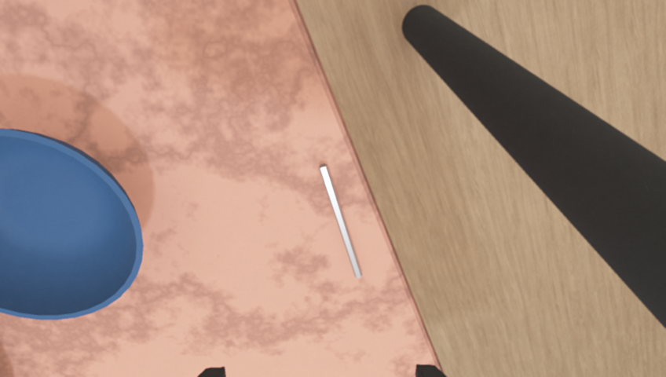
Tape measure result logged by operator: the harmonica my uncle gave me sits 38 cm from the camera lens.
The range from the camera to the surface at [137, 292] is 27.7 cm.
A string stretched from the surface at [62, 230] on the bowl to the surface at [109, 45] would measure 10 cm.
